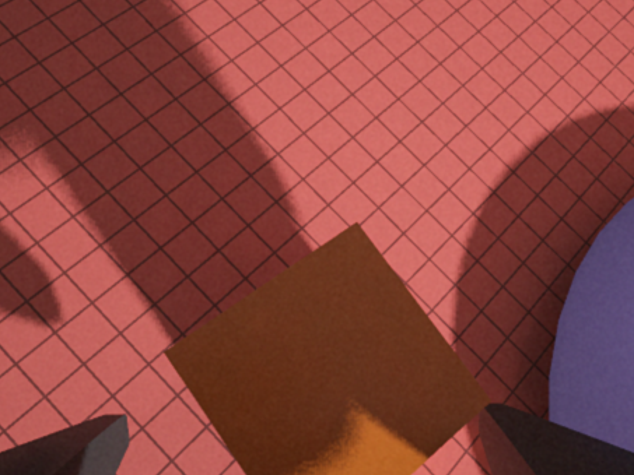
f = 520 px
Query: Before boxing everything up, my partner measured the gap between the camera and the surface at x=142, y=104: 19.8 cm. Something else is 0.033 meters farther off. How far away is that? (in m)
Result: 0.231 meters.
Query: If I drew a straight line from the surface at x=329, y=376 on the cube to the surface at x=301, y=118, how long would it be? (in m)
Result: Around 0.115 meters.
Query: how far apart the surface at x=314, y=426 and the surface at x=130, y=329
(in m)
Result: Around 0.083 meters.
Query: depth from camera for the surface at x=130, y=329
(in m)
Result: Around 0.175 meters.
